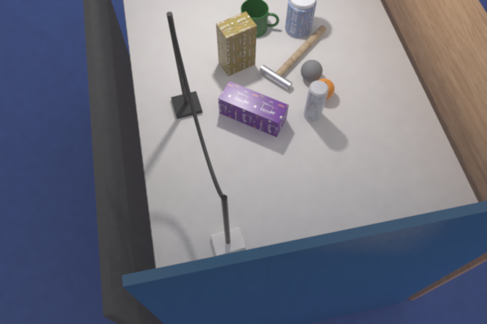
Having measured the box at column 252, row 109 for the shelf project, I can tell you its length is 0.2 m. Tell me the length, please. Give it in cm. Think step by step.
Actual span = 20.0 cm (as stated)
Answer: 20.0 cm
